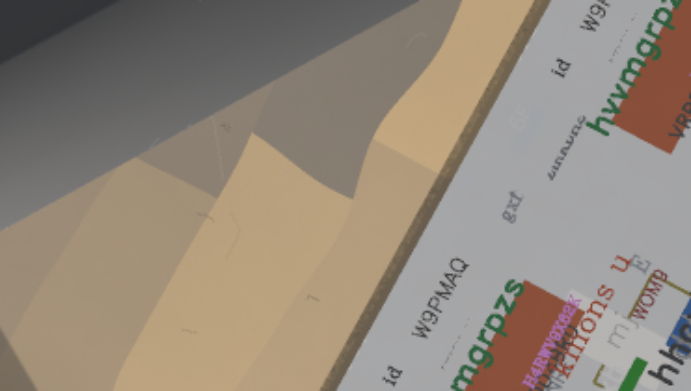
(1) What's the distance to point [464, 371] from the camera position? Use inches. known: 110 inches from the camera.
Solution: That's given as 110 inches.
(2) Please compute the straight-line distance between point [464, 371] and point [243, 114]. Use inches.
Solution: 42.9 inches
